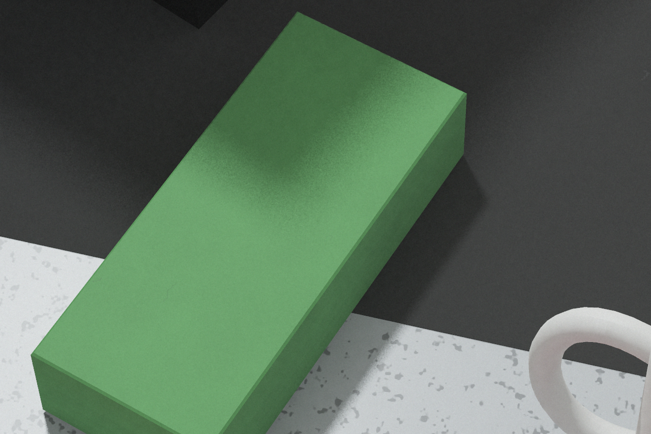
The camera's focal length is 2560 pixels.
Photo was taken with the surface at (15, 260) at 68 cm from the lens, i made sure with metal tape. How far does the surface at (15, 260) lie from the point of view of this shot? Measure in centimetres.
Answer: 68 cm.
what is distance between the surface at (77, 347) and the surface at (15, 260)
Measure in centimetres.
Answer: 5.7 cm.
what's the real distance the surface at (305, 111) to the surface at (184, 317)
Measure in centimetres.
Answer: 6.9 cm.
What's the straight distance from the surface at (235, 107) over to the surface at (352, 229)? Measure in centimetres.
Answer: 4.9 cm.
